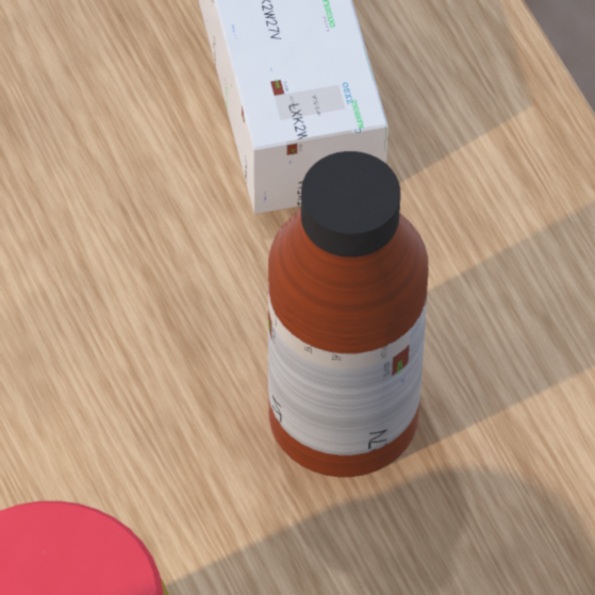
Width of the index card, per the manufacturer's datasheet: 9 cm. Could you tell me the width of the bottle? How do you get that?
Distance from the camera ≈ 114.9 cm
Edges: (268, 313), (425, 313)
Size in the image = 425 - 268 = 157 px
Focal length ≈ 3690 px
Real size = distance from the camera · size in the image / focal length = 114.9 · 157 / 3690 = 4.9 cm
